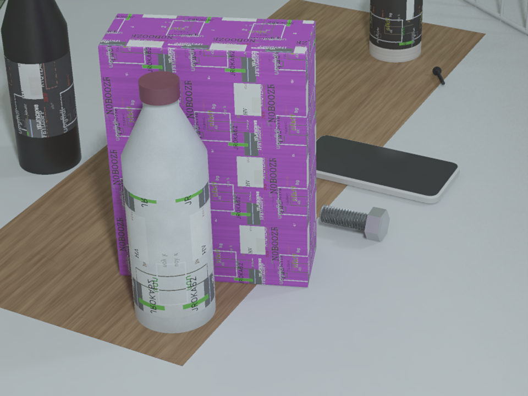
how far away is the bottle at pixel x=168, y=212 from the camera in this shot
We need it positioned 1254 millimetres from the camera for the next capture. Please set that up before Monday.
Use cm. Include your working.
Real size ≈ 20.9 cm
Endpoints: (157, 71), (178, 332)
Size in the image = sqrt((178 - 157)^2 + (332 - 71)^2) = 262 px
Focal length ≈ 1340 px
Depth = focal length * real size / size in the image = 1340 * 20.9 / 262 = 106.9 cm
